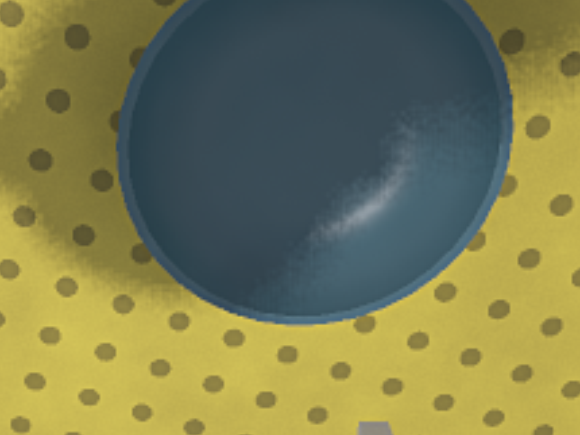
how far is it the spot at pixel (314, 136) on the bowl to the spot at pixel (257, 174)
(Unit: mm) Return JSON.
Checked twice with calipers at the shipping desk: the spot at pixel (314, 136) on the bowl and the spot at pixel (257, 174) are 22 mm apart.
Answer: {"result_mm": 22}
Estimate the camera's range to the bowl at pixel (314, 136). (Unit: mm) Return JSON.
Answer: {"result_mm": 294}
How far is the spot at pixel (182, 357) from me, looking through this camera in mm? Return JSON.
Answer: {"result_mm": 327}
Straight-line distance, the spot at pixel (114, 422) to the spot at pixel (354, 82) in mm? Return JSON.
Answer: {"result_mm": 157}
